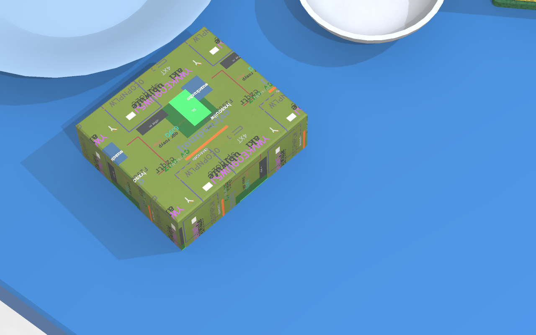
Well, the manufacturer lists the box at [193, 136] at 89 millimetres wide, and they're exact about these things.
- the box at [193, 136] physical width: 89 millimetres.
